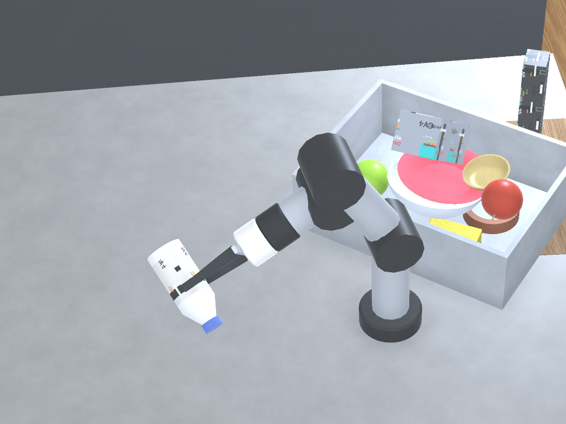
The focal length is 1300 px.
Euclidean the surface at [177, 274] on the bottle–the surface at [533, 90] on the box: 0.79 m
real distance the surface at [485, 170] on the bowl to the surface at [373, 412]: 0.5 m
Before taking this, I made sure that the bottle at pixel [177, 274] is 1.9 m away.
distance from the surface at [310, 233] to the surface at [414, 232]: 0.36 m
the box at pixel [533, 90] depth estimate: 2.3 m
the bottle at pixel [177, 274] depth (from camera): 1.9 m
